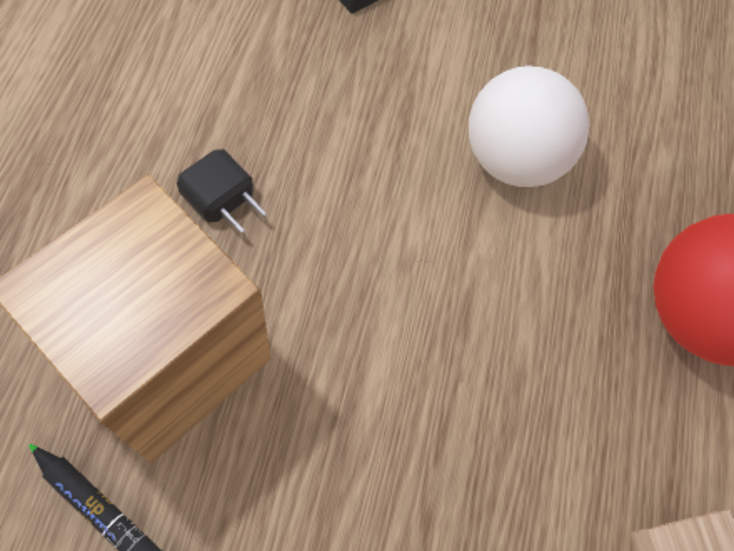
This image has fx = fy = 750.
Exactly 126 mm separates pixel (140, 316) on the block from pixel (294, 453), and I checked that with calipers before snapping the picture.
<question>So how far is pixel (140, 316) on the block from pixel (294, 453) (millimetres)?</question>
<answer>126 mm</answer>
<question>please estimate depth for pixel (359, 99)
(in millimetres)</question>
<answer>around 476 mm</answer>
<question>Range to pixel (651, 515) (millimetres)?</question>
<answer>around 392 mm</answer>
